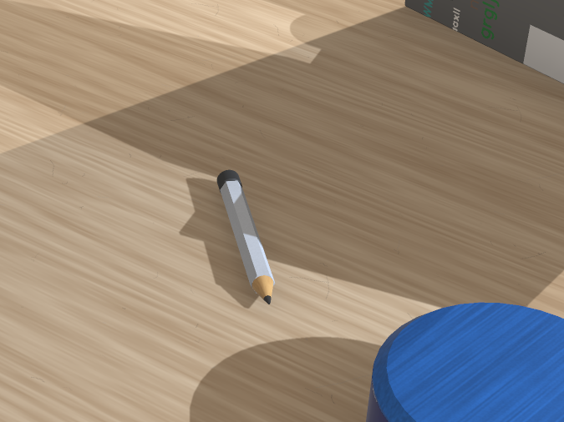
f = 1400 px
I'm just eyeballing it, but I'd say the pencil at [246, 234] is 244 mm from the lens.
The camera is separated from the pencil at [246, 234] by 534 mm.
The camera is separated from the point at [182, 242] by 542 mm.
